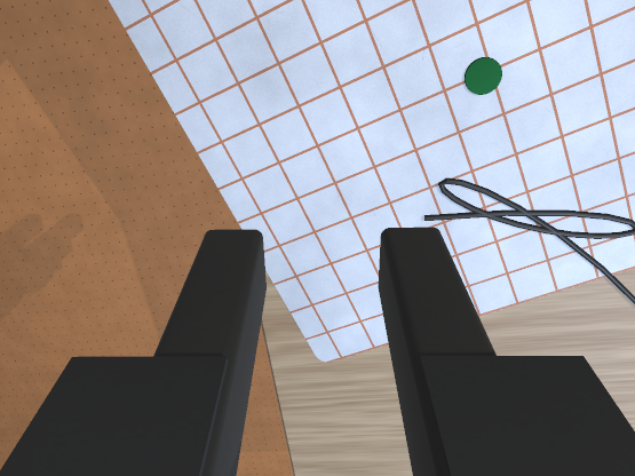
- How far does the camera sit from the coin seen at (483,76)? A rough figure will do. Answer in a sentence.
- It's 29 centimeters away.
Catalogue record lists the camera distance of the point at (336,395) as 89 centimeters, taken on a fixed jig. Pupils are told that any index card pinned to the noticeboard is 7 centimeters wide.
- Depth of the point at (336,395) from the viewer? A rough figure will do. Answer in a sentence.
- The camera is 89 centimeters from the point at (336,395).
